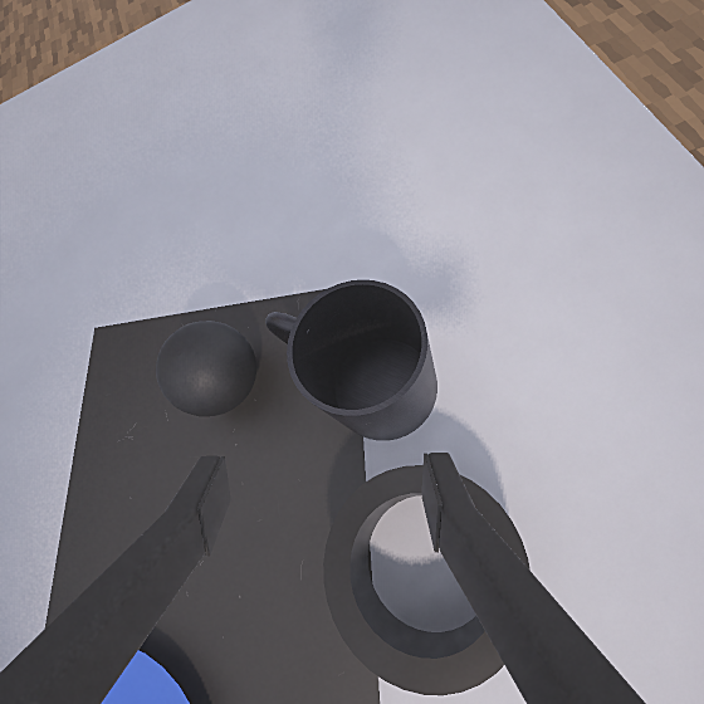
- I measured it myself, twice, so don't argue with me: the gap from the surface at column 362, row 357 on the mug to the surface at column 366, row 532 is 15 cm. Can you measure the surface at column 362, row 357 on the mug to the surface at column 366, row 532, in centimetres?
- 15 cm
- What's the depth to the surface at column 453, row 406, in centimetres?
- roughly 37 cm
